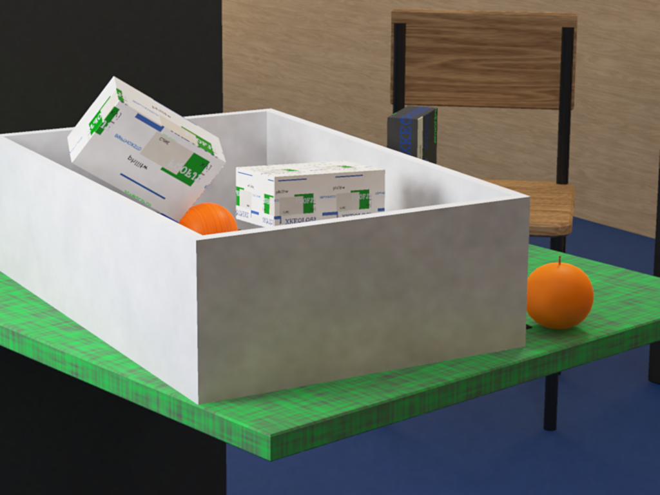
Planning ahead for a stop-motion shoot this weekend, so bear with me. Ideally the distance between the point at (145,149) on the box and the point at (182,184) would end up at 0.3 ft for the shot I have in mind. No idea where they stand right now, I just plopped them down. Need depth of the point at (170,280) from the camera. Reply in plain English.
Maybe 6.1 ft.

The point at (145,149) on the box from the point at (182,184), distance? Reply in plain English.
Roughly 0.2 ft.

